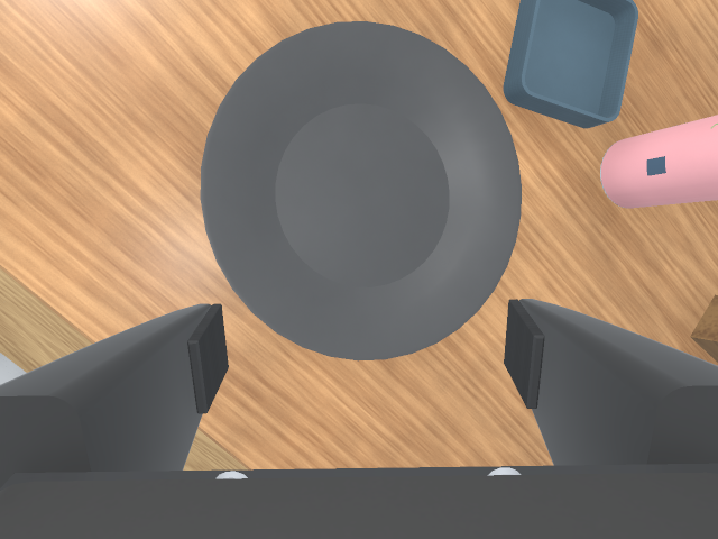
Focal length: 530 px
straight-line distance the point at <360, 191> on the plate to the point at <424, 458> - 0.191 m
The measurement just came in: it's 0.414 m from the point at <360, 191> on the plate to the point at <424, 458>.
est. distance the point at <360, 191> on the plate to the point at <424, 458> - 0.414 m
